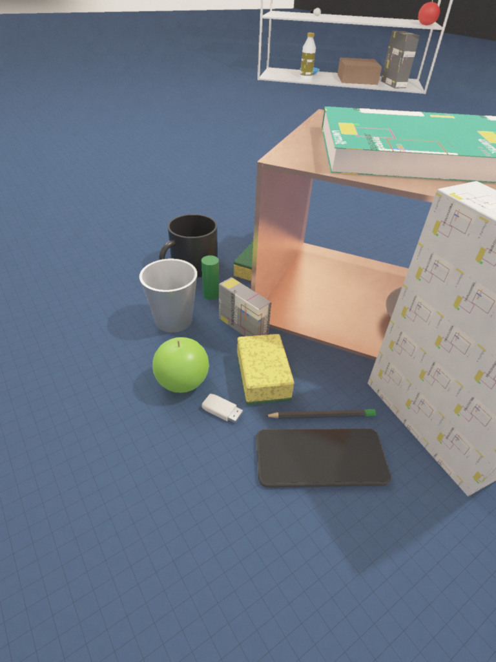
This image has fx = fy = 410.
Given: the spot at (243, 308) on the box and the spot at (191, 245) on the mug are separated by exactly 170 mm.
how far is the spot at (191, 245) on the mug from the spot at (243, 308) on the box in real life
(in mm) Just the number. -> 170
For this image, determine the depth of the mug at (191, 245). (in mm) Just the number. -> 671
